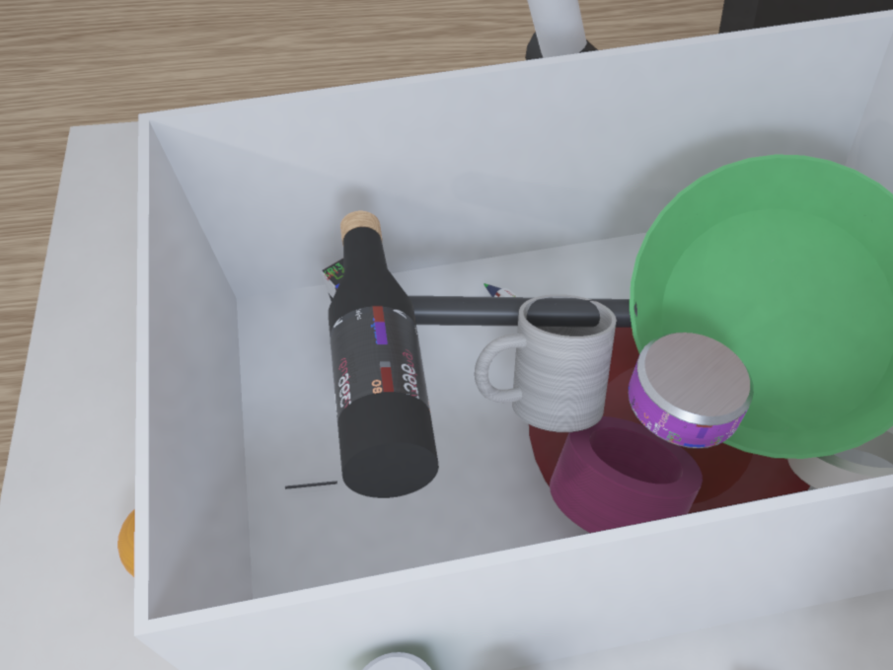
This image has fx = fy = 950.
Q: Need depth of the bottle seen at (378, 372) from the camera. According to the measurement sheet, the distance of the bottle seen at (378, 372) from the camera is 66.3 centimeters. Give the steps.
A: Depth: about 66.3 cm, as given
So the depth is 66.3 cm.
